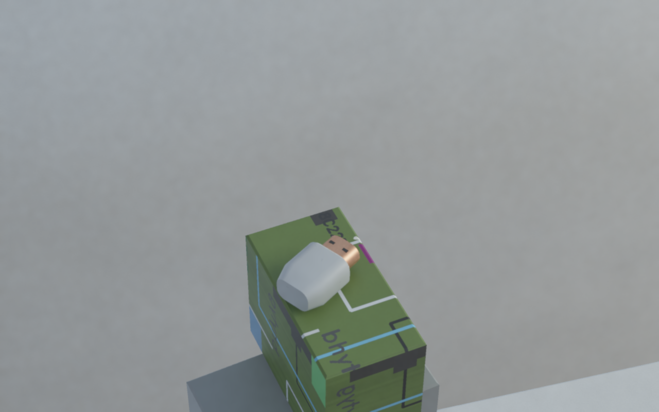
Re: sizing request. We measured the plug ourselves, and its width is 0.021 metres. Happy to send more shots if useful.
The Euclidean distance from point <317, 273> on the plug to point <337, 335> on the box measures 0.025 metres.
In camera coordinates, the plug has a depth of 0.523 metres.
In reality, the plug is 0.021 metres wide.
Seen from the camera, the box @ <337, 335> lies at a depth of 0.519 metres.
